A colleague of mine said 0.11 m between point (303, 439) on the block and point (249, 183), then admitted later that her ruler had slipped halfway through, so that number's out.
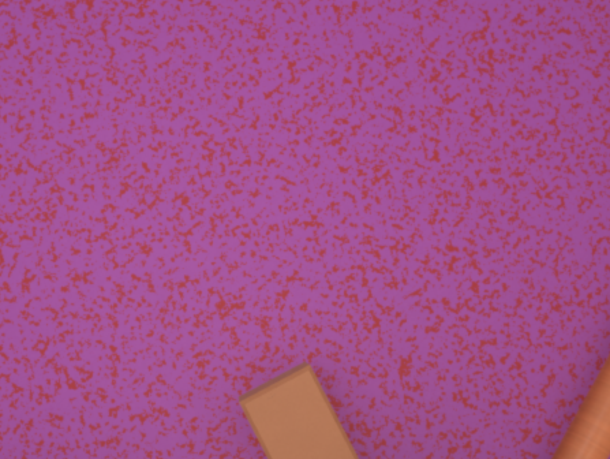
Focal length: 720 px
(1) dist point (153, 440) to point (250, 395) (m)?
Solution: Around 0.042 m.
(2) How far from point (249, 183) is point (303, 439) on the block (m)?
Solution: Straight line: 0.094 m.
